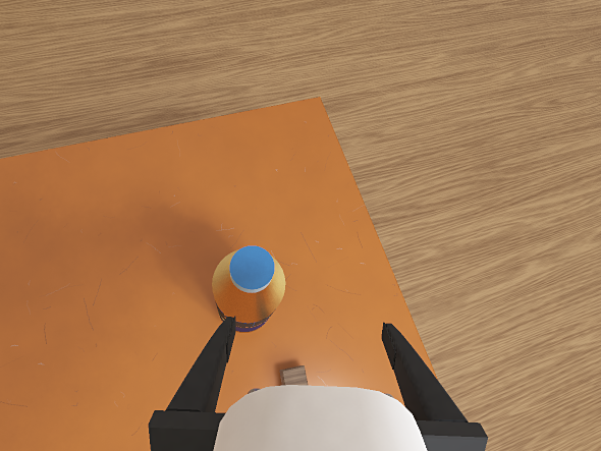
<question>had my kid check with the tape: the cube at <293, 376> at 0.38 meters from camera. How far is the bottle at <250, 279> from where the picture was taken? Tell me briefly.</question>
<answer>It's 0.25 meters away.</answer>
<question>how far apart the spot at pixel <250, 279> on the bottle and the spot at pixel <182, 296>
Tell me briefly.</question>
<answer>Straight line: 0.19 meters.</answer>
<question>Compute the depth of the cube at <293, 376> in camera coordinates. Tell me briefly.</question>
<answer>It's 0.38 meters away.</answer>
